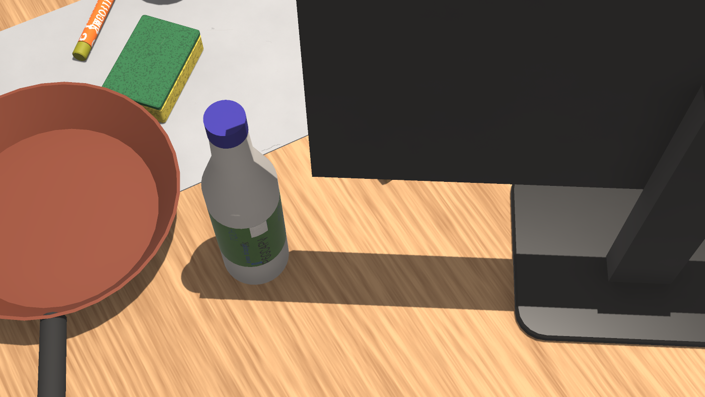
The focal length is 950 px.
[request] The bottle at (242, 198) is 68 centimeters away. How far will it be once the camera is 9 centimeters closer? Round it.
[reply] 59 centimeters.
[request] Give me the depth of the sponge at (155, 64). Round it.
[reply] 88 centimeters.
